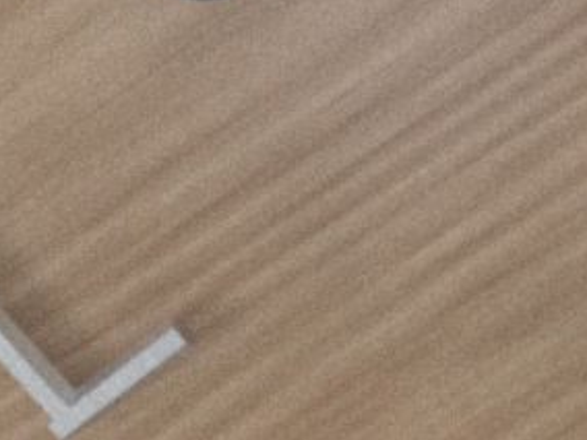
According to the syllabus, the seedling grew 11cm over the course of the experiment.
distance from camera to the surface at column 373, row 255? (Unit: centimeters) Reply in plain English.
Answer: 15.2cm.
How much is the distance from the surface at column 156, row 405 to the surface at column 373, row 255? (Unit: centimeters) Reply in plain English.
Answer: 4.2cm or so.
